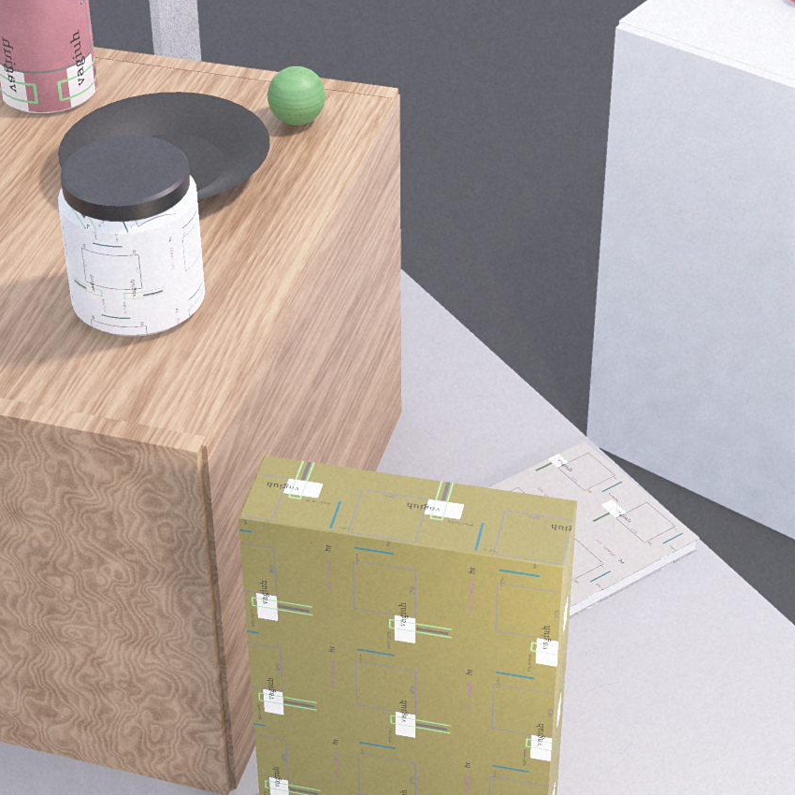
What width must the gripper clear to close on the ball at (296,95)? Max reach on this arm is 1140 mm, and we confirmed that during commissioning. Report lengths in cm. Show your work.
Distance from the camera ~ 139.8 cm
Edges: (267, 95), (325, 95)
Size in the image = 325 - 267 = 58 px
Focal length ~ 1930 px
Real size = distance from the camera * size in the image / focal length = 139.8 * 58 / 1930 = 4.2 cm
